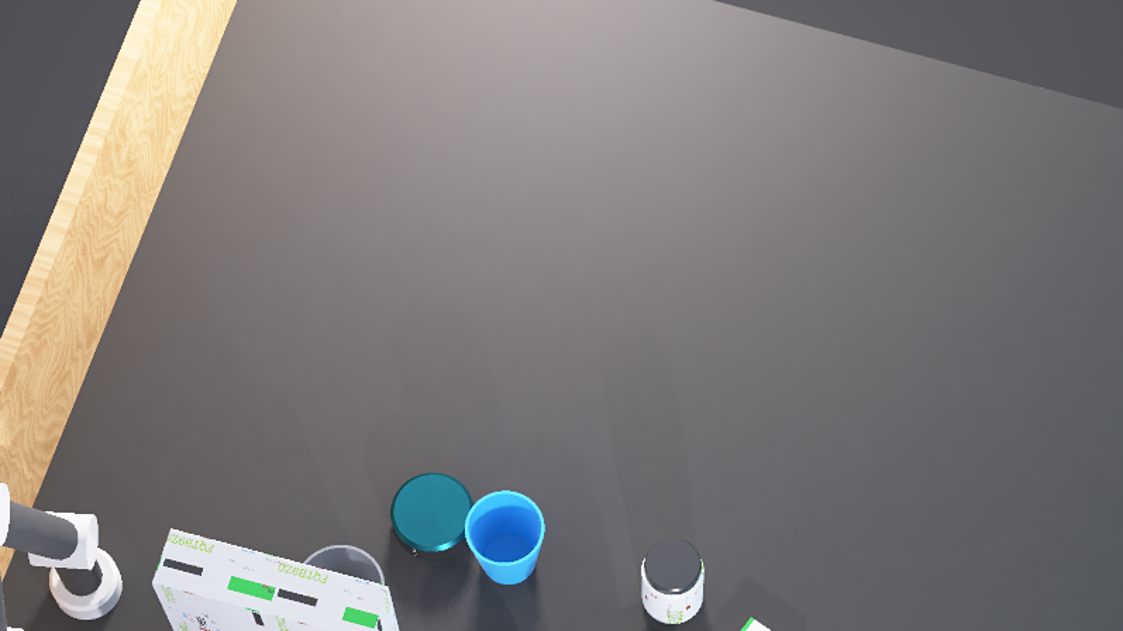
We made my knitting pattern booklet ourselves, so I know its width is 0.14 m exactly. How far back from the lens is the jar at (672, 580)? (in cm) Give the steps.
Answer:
Actual size ≈ 5.7 cm
Edges: (643, 580), (702, 580)
Size in pixels = 702 - 643 = 59 px
Focal length ≈ 3190 px
Depth = focal length * actual size / size in pixels = 3190 * 5.7 / 59 = 308.2 cm
